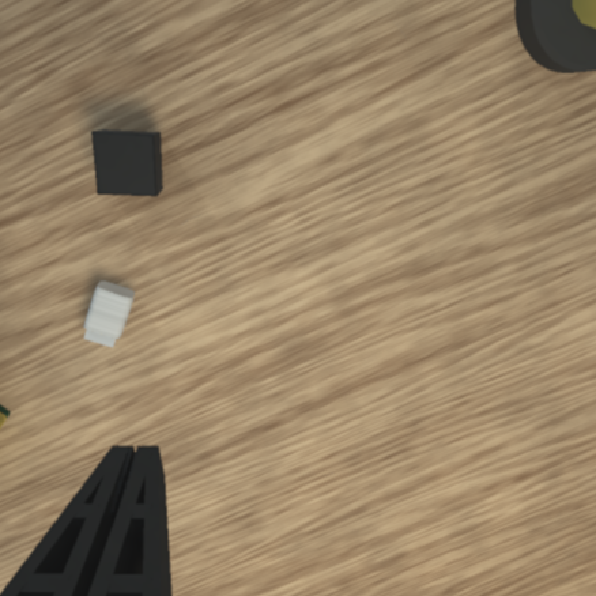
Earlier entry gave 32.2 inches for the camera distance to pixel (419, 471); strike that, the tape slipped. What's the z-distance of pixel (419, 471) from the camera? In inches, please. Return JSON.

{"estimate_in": 17.3}

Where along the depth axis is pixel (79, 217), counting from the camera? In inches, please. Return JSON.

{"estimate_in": 12.4}

